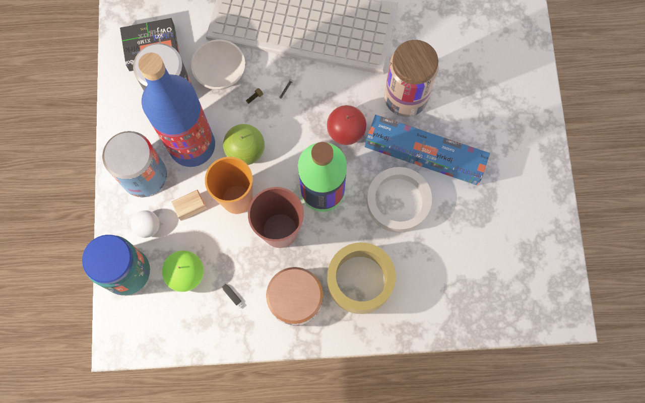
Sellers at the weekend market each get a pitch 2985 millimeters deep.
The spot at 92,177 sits 1952 millimeters from the camera.
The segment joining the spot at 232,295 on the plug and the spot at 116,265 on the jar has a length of 187 millimeters.
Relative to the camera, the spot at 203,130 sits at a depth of 1123 millimeters.
